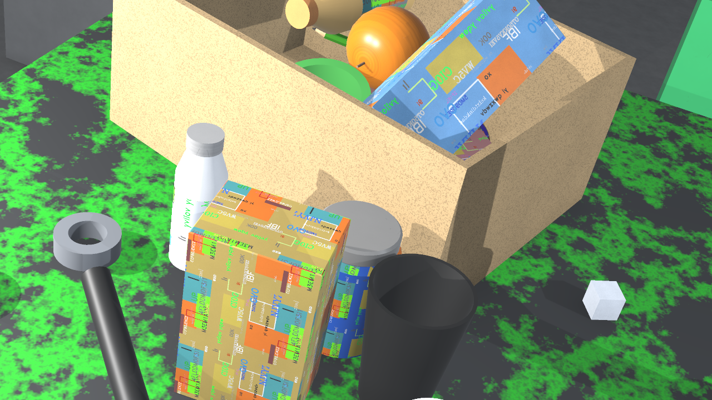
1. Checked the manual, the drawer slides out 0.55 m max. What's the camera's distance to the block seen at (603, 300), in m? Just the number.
0.859
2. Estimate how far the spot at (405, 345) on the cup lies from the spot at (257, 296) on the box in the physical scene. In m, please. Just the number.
0.111
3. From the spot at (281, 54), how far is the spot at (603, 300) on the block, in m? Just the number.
0.506
